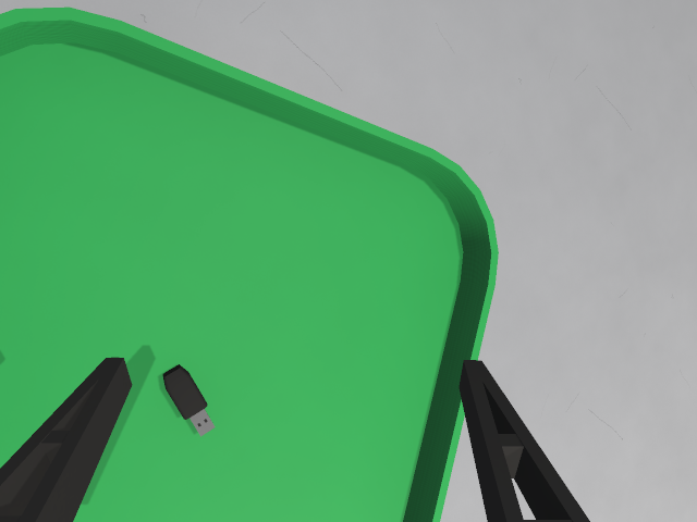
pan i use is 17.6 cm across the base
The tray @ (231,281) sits 27.7 cm from the camera.
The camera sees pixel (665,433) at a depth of 42.1 cm.
